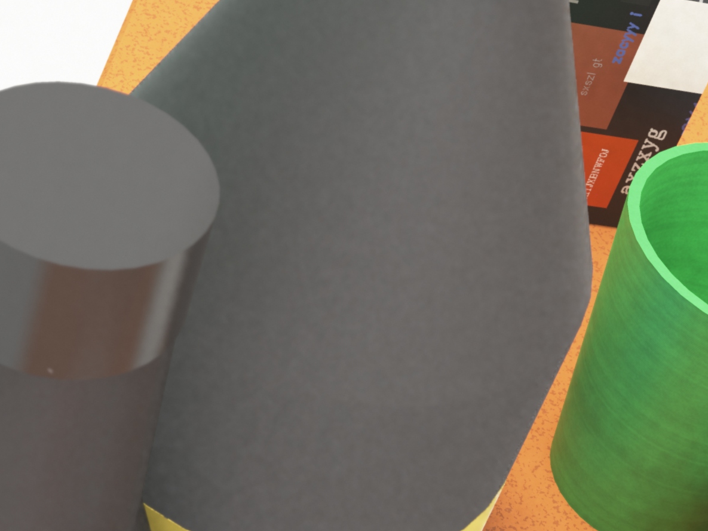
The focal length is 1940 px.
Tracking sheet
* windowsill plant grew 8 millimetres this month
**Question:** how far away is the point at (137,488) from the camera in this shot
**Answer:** Roughly 236 millimetres.

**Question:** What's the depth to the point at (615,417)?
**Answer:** Looks like 482 millimetres.

